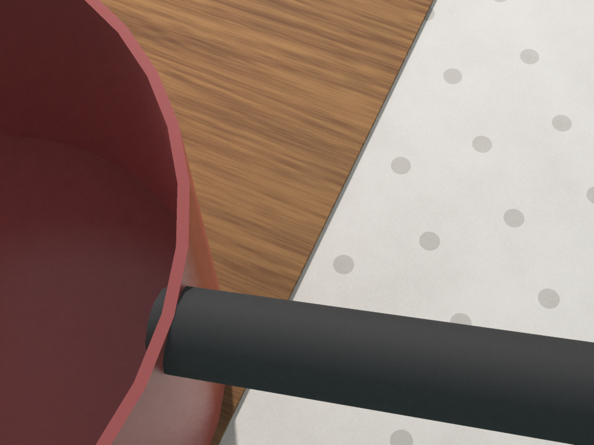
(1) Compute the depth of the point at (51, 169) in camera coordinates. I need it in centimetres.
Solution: 34.1
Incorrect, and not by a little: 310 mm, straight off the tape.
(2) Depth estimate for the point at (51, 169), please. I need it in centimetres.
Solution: 31
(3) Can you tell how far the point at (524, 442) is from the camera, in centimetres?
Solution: 26.9
